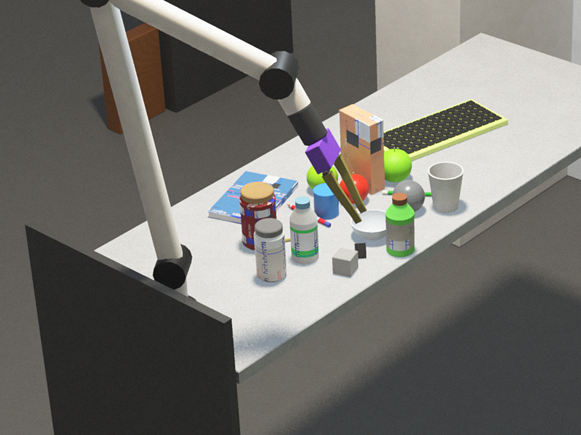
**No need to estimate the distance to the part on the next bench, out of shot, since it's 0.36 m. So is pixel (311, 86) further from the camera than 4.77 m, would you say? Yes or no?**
Yes.

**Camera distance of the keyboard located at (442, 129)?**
4.19 m.

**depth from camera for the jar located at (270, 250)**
3.67 m.

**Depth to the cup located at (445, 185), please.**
3.87 m.

